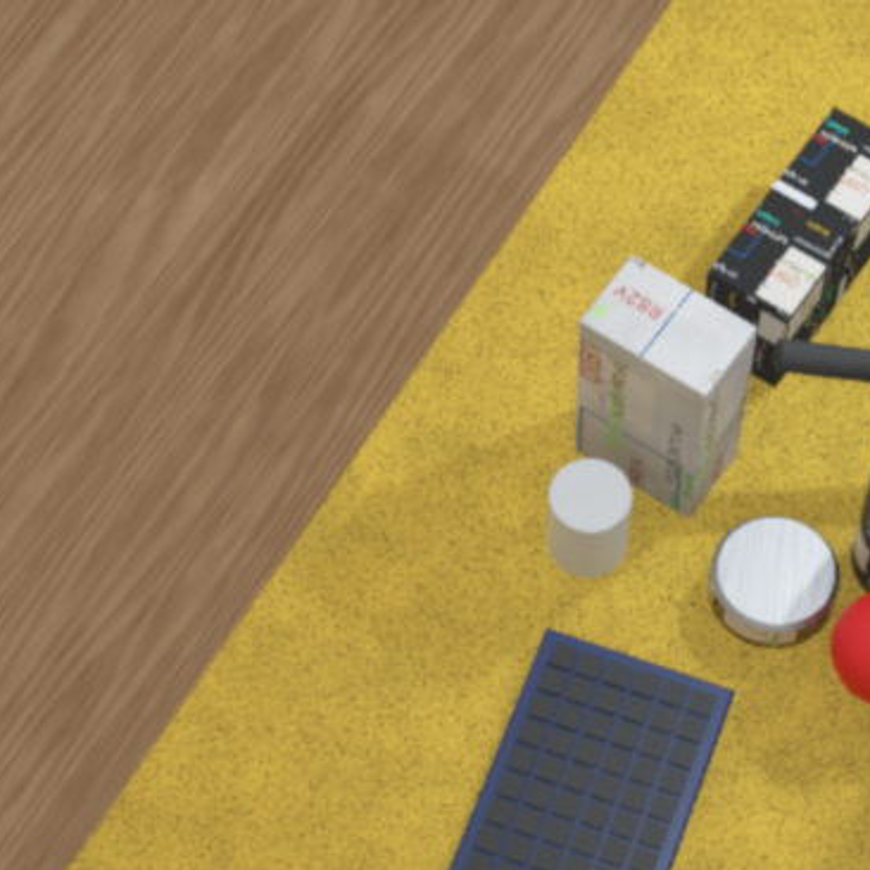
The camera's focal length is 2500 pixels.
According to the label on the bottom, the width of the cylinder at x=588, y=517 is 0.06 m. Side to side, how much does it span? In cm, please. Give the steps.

Physical span = 6.0 cm (as stated)
There's nothing to calculate: the width is 6.0 cm.
